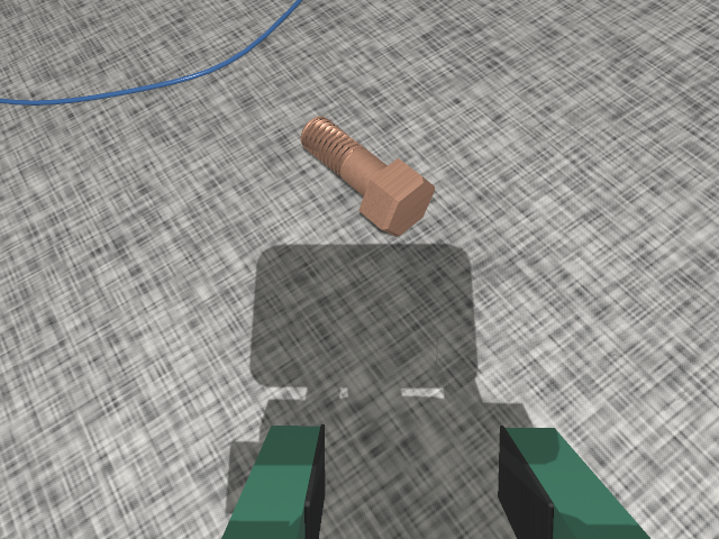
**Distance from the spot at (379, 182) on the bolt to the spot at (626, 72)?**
That's roughly 7in.

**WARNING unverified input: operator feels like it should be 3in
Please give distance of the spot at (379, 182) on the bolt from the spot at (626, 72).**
I get 7in.

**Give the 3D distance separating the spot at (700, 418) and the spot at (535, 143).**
It's about 6in.

